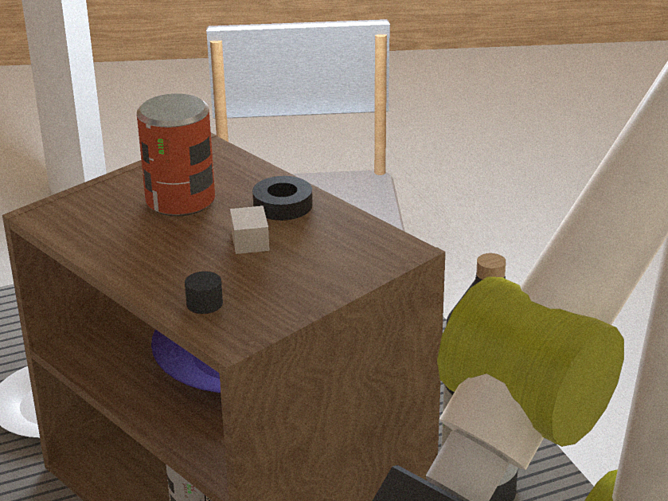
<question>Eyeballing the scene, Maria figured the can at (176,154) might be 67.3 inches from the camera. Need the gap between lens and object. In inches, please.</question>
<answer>52</answer>
